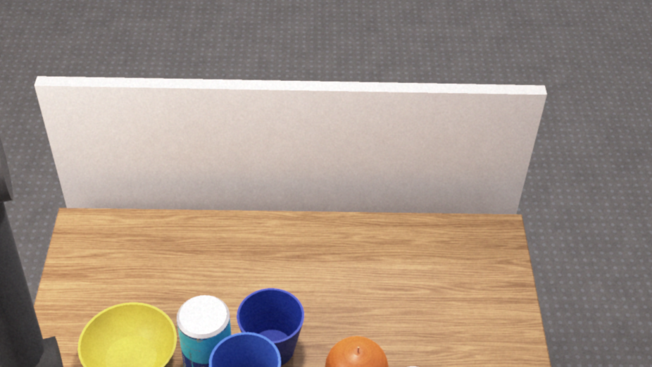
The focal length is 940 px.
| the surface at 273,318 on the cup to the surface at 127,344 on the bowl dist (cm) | 20.1 |
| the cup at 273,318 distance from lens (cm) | 129.3 |
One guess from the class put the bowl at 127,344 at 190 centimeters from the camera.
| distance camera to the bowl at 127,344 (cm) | 128.4 |
